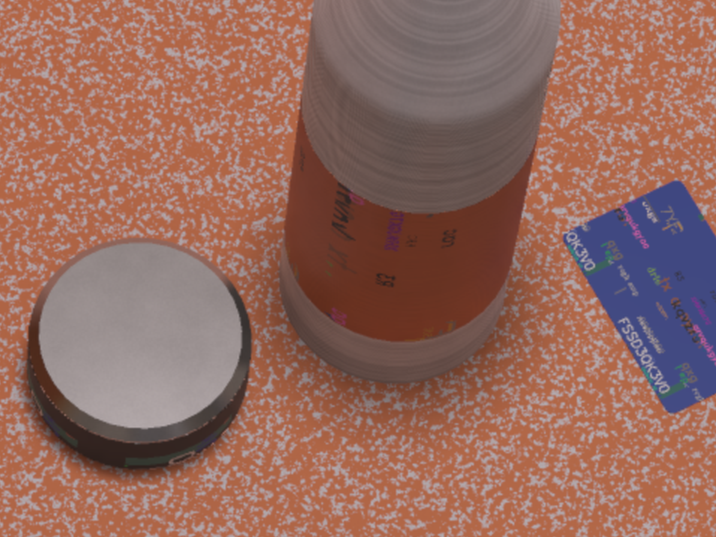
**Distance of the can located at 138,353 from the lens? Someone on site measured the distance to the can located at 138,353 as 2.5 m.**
From what you told me, 2.5 m.

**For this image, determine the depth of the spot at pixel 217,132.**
It's 2.58 m away.

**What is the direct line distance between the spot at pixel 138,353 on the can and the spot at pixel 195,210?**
It comes to 0.09 m.

